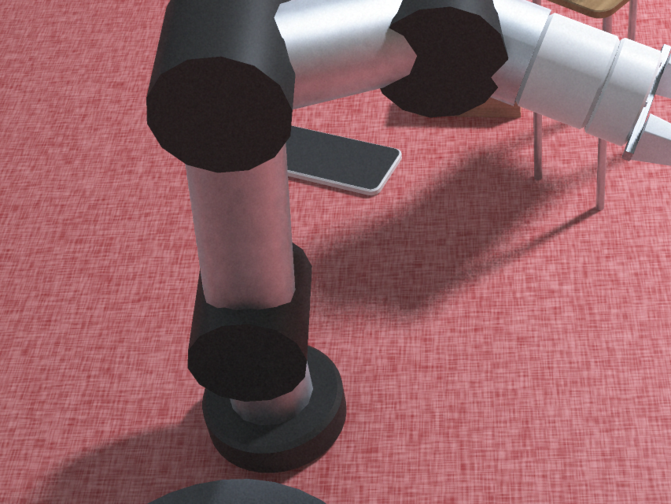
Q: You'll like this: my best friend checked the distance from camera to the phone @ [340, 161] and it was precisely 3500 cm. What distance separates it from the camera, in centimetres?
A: About 124.2 cm, going by the photo. Is 3500 cm a typo?
